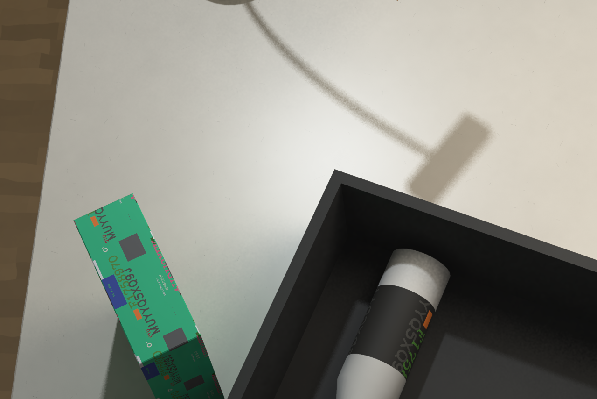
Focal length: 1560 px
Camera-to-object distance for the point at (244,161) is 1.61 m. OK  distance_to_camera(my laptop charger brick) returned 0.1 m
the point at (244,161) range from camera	1.61 m
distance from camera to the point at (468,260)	1.49 m
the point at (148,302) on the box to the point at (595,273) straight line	0.4 m
